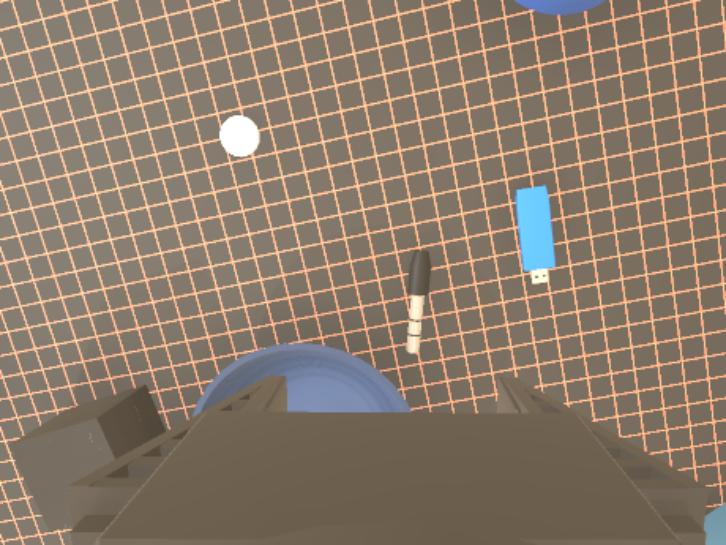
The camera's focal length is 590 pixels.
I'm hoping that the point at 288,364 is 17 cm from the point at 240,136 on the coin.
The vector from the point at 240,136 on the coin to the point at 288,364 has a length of 11 cm.
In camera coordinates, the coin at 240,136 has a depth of 29 cm.
